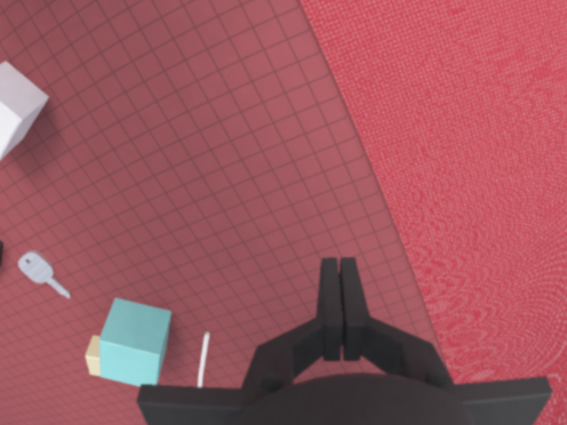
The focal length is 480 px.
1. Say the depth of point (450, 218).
1193 millimeters
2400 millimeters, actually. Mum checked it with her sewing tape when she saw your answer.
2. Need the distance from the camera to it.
2400 millimeters
